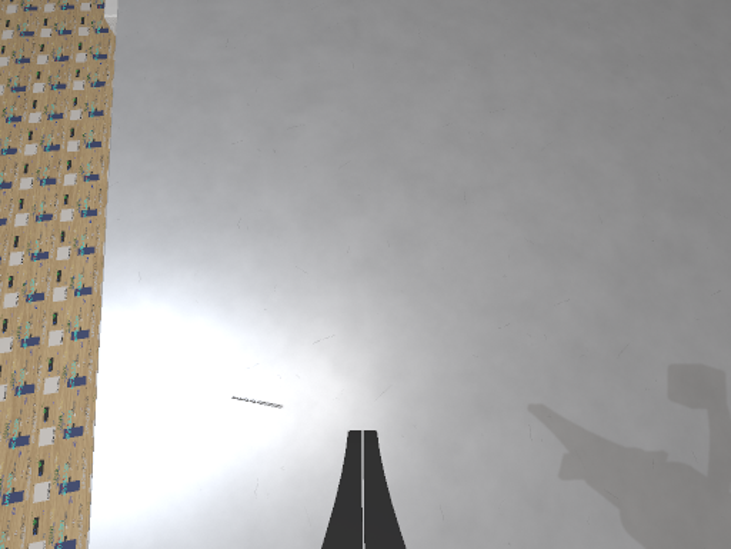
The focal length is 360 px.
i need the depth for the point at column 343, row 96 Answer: It's about 56.3 cm away.
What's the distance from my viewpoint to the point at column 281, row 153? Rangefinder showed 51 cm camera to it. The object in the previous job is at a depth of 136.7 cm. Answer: According to the information above, 51 cm.
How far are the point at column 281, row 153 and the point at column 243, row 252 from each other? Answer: 15.4 cm
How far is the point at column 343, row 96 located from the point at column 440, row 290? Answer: It comes to 32.7 cm.
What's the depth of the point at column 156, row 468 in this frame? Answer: The depth is 37.9 cm.
